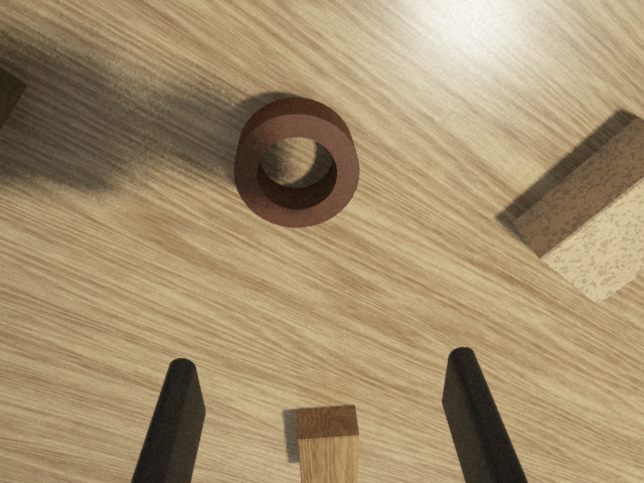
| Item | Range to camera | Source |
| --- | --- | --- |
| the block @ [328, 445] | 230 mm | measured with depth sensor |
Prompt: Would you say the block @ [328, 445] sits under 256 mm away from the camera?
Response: Yes.

